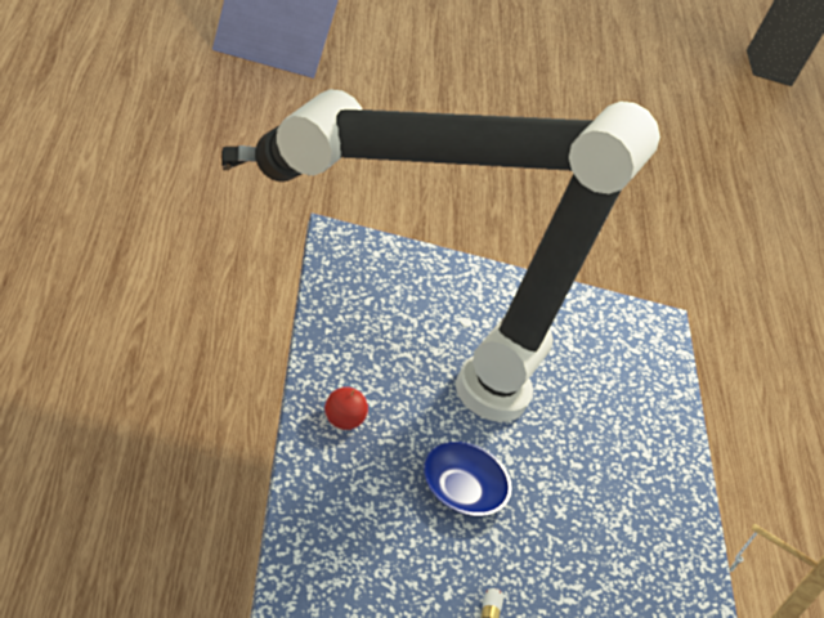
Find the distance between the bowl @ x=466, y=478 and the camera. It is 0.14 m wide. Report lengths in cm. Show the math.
Real span ≈ 14.0 cm (your figure)
Edges: (426, 458), (508, 499)
Span in the image = √((508 − 426)² + (499 − 458)²) = 92 px
Focal length ≈ 1360 px
Depth = focal length × real span ÷ span in the image = 1360 × 14.0 ÷ 92 = 207.0 cm
